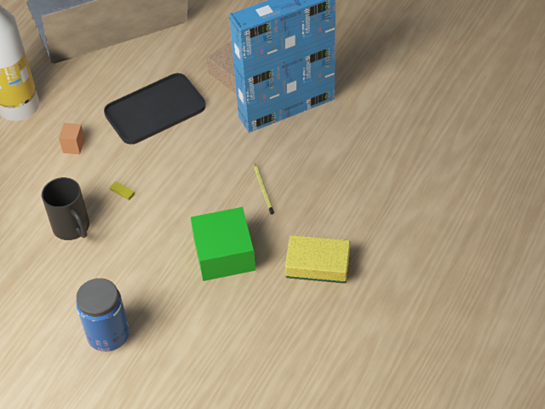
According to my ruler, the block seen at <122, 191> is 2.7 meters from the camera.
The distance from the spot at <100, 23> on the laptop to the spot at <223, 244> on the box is 0.75 meters.
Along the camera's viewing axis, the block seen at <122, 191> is 2.7 meters out.
